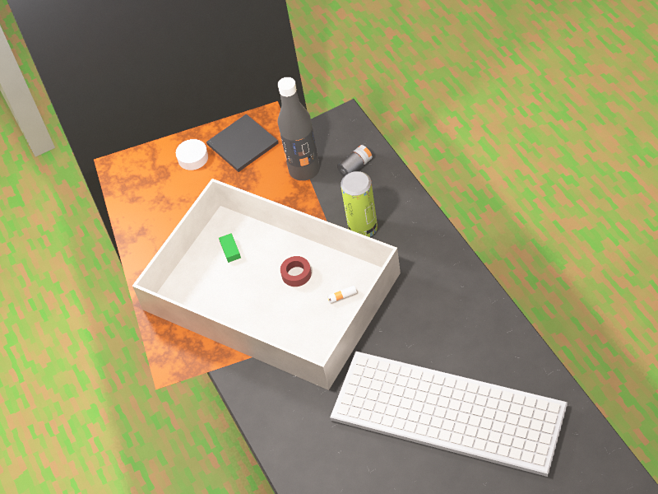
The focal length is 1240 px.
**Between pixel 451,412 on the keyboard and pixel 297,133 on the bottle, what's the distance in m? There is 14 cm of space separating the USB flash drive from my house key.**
0.58 meters

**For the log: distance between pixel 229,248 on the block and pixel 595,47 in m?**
1.54 meters

